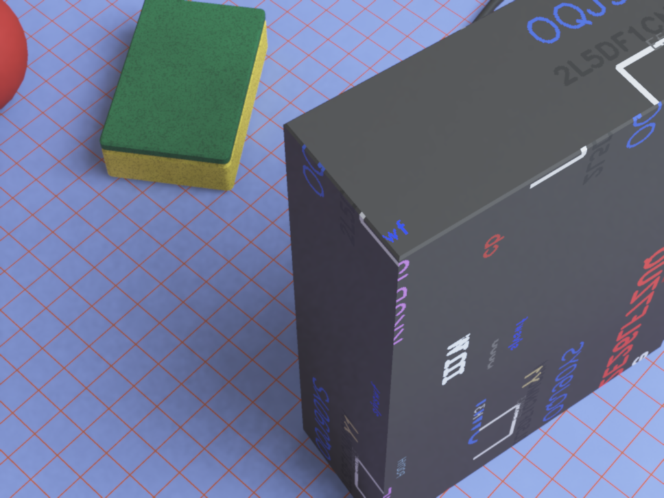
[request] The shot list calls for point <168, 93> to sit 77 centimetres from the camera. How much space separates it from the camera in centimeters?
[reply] 62.8 centimetres.
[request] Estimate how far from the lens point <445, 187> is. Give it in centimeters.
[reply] 36.6 centimetres.
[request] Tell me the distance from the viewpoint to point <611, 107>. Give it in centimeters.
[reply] 38.1 centimetres.
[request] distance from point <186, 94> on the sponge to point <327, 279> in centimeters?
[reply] 23.7 centimetres.
